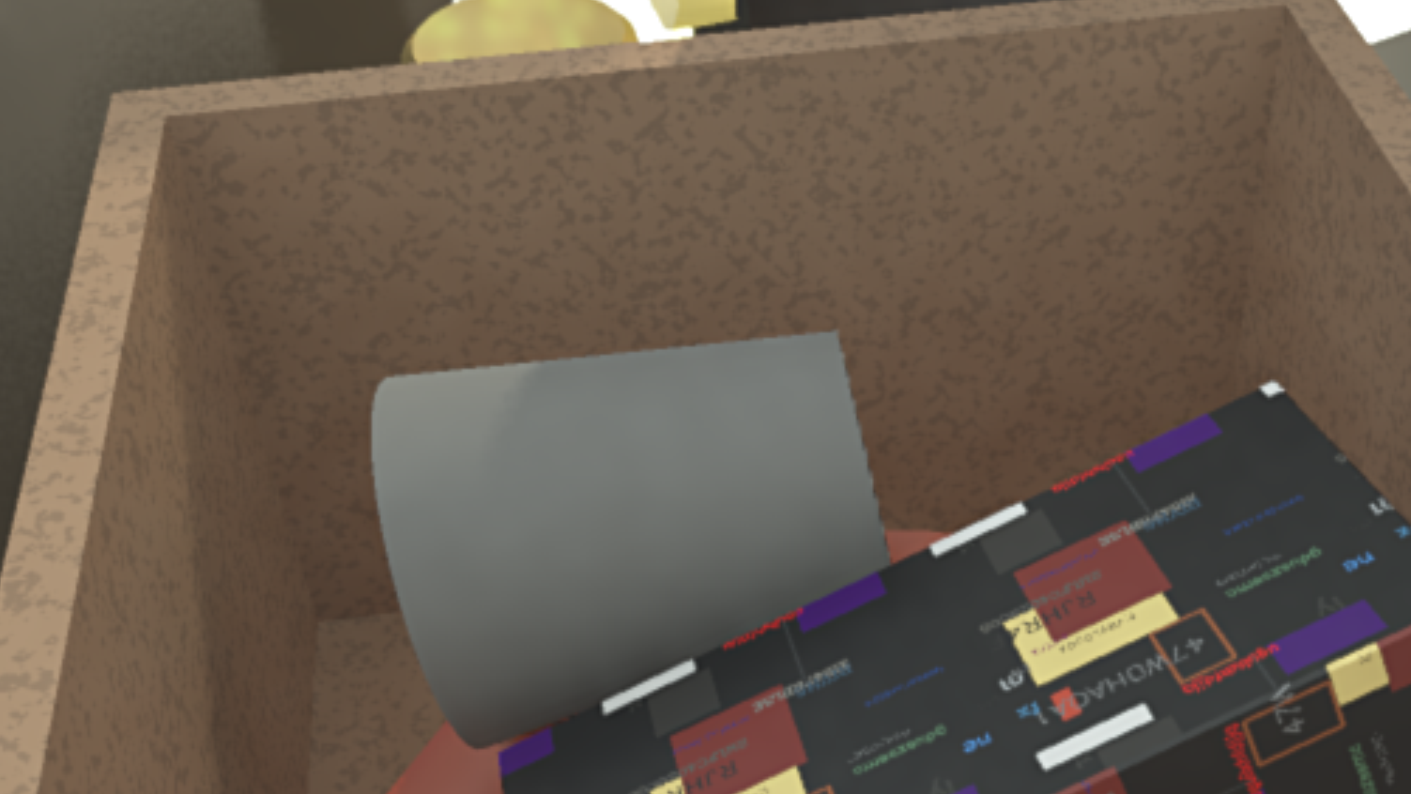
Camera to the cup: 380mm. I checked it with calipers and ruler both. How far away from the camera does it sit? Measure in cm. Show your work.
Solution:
Depth ≈ 38.0 cm (your figure)
No estimate is needed, so the answer is 38.0 cm.
